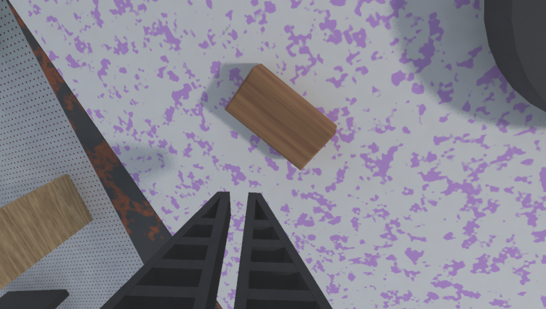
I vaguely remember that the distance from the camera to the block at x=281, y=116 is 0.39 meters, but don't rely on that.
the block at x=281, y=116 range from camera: 0.14 meters.
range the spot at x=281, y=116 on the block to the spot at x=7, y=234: 1.35 meters.
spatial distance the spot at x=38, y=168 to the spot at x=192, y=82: 1.55 meters.
